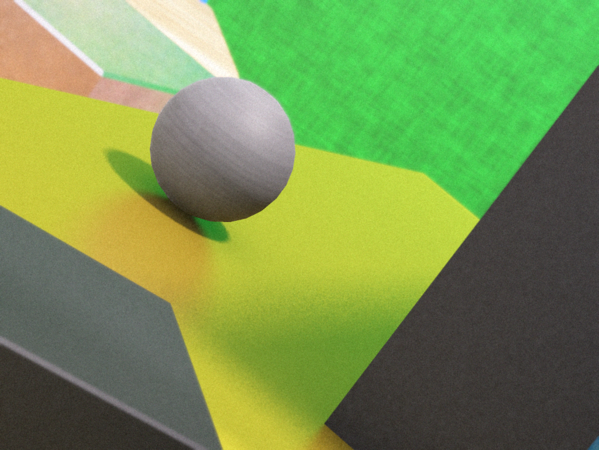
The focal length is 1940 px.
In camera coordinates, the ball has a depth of 0.55 m.
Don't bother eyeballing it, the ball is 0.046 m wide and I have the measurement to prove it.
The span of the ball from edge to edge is 0.046 m.
